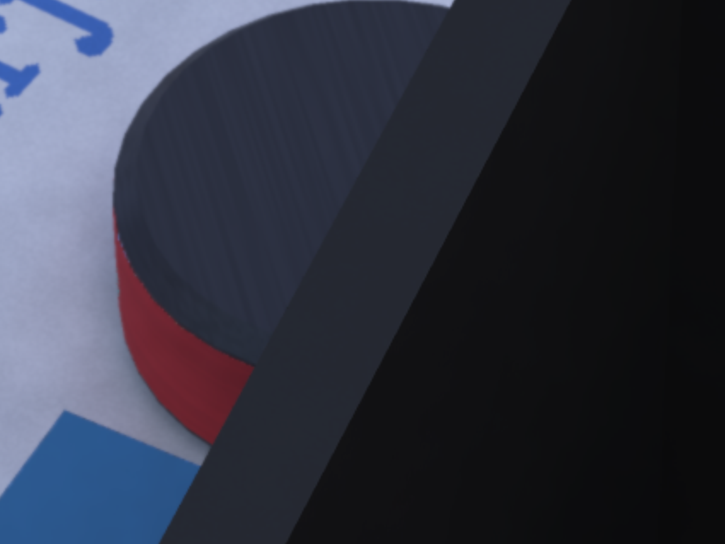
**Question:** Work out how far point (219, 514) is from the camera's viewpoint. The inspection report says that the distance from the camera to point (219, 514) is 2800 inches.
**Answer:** It looks closer to 27 inches, so I'd double-check that 2800 inches.

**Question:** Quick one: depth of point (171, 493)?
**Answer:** Approx. 35 inches.

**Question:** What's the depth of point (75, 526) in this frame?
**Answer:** Approx. 35 inches.

